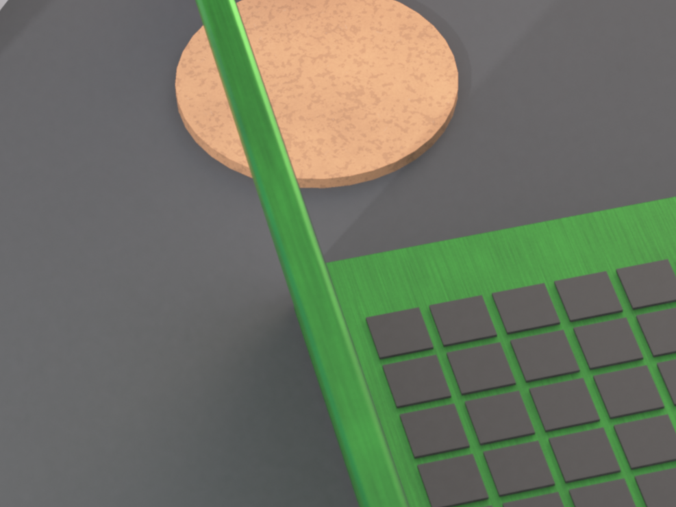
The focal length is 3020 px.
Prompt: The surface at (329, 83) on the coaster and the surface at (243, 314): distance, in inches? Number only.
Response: 3.9

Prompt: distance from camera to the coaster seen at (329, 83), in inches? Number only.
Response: 37.6

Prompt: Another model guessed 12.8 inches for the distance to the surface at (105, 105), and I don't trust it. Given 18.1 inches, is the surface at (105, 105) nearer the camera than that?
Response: no

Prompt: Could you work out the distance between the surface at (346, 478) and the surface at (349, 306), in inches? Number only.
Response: 2.2

